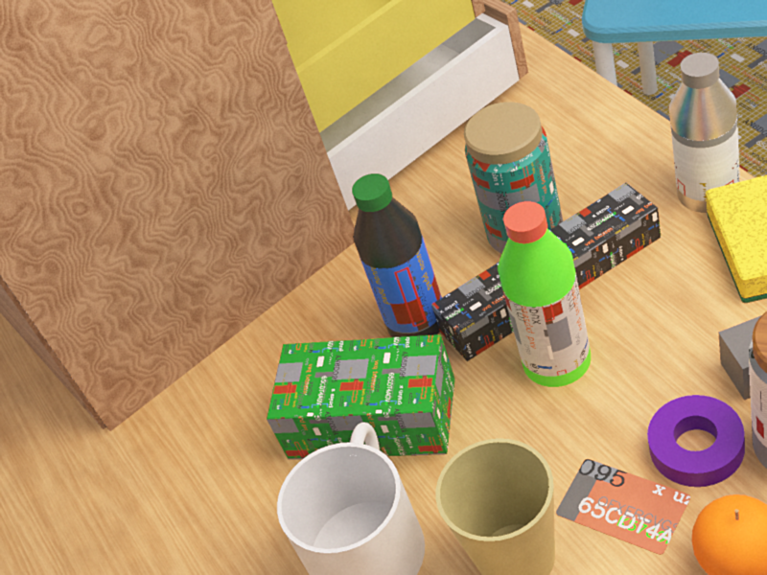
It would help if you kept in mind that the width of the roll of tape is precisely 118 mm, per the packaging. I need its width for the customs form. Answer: 118 mm
